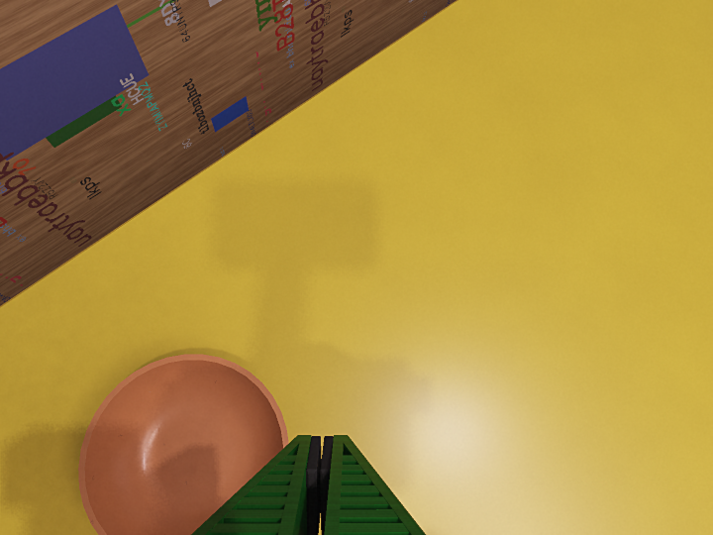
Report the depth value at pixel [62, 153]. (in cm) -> Approx. 51.9 cm
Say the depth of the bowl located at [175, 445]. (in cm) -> Approx. 29.9 cm
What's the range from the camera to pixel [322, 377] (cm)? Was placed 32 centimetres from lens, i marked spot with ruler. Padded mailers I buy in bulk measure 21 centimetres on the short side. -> 32 cm
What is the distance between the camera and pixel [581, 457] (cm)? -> Approx. 31.7 cm
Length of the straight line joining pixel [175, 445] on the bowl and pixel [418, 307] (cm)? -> Approx. 15.8 cm
